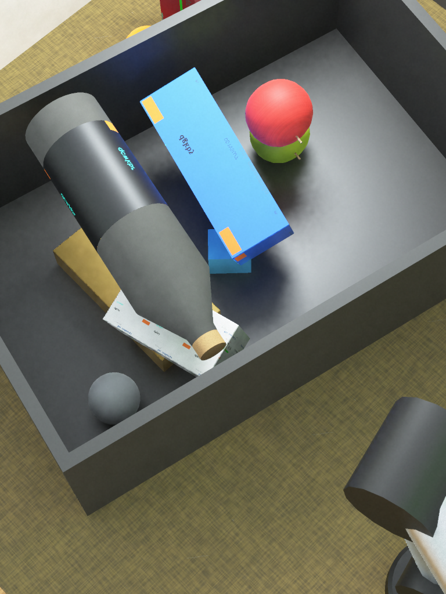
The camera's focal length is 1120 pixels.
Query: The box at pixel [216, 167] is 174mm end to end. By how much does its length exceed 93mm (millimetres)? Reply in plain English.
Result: That would be 81mm.
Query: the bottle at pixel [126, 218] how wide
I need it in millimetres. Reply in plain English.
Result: Edge to edge, the bottle at pixel [126, 218] spans 69mm.
